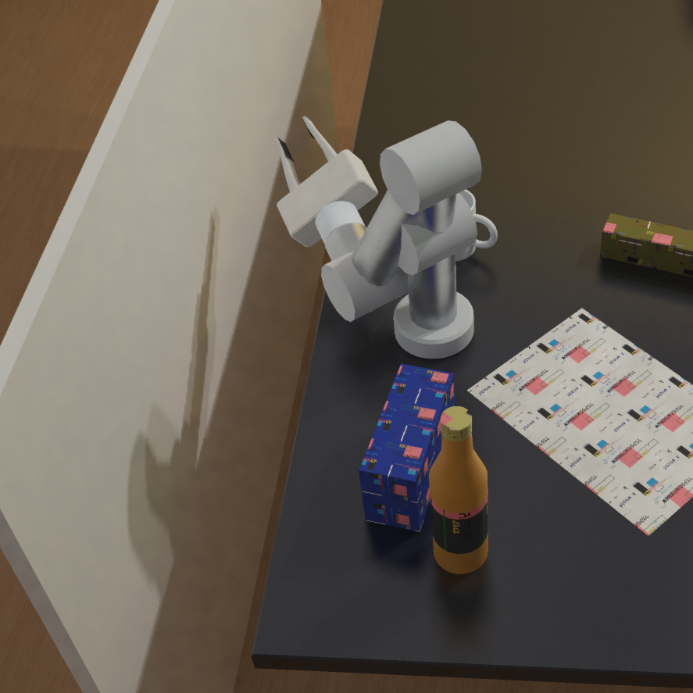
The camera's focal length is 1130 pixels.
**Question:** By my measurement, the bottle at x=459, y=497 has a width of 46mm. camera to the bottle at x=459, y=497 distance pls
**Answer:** approx. 905mm

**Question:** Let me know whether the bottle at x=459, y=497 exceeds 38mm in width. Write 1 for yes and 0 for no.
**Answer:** 1

